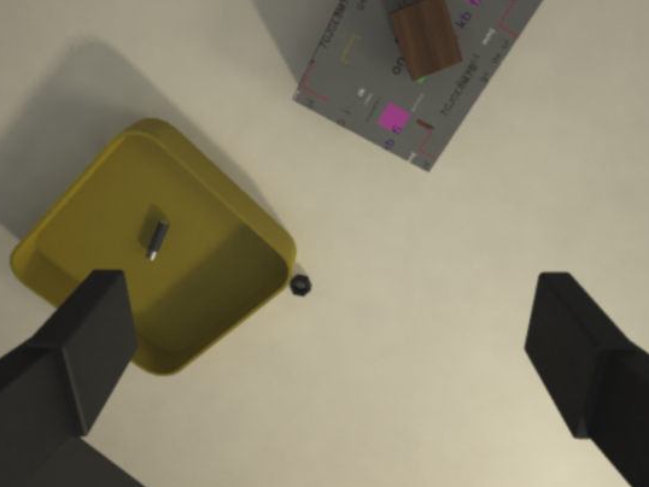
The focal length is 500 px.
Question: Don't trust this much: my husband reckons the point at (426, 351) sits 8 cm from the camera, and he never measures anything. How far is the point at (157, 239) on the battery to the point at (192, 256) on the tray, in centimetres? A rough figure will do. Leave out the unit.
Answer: 4

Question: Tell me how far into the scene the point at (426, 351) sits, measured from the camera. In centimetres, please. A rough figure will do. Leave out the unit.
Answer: 54

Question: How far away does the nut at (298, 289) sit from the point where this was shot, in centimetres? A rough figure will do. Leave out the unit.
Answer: 51

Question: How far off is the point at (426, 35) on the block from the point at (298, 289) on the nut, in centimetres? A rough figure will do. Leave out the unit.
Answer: 28

